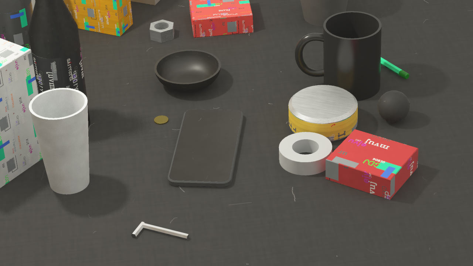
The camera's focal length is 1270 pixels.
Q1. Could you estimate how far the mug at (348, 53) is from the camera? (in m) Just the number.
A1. 1.59

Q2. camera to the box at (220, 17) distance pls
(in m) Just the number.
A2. 1.77

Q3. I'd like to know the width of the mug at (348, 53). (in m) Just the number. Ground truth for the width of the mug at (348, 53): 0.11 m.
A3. 0.11

